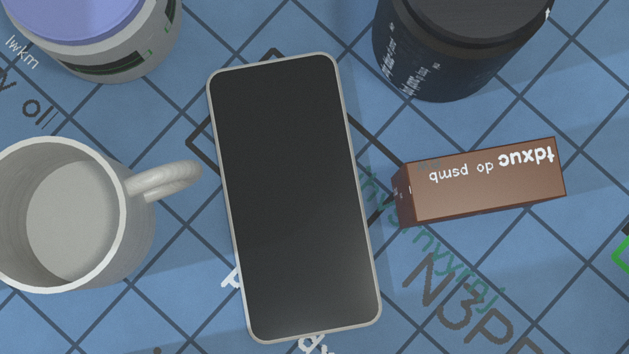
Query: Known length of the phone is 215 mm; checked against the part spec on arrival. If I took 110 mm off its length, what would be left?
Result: 105 mm.
